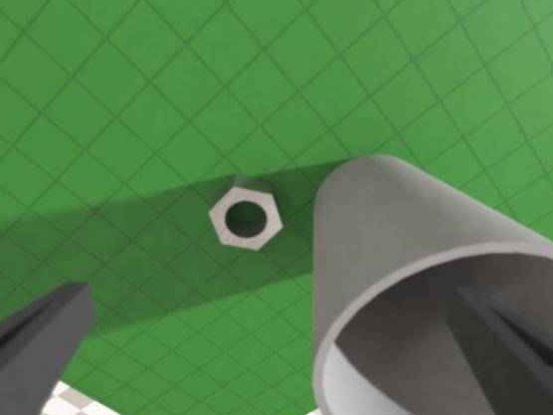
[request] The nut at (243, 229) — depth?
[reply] 191 mm
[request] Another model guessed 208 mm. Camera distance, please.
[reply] 191 mm
